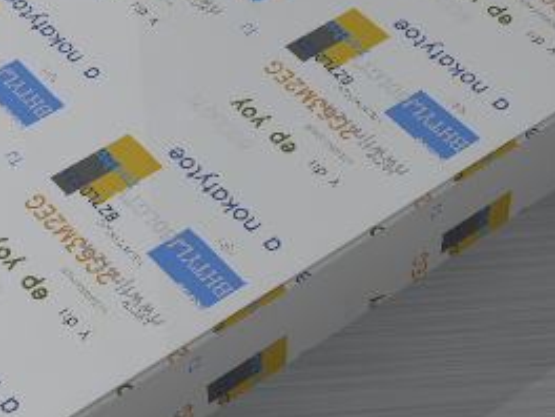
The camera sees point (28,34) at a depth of 33.6 cm.
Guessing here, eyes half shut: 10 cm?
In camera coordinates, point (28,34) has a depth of 33.6 cm.
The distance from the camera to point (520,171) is 32.6 cm.
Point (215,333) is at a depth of 29.2 cm.
